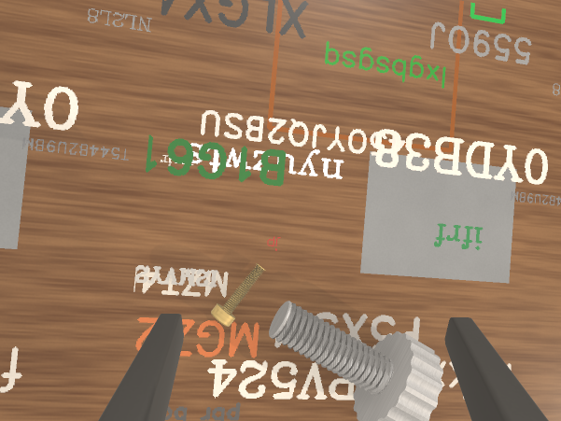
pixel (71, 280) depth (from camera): 0.18 meters
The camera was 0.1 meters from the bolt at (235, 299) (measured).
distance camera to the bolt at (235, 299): 0.1 meters
